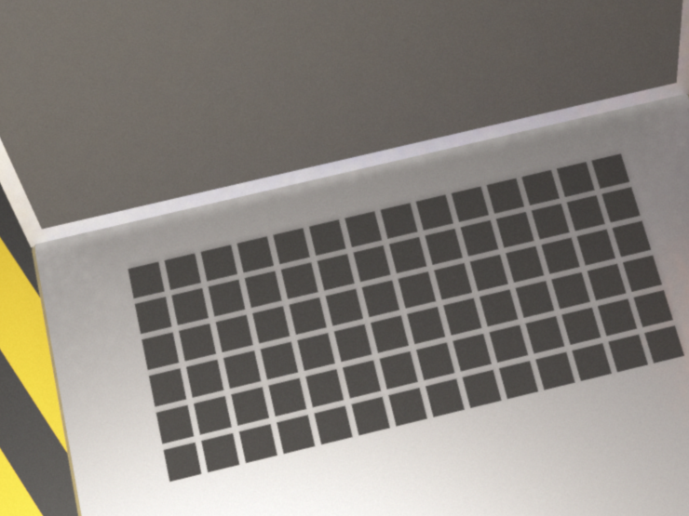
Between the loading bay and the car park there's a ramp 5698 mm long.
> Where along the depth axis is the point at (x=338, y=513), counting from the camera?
approx. 616 mm
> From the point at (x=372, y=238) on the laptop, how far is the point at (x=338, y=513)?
approx. 140 mm
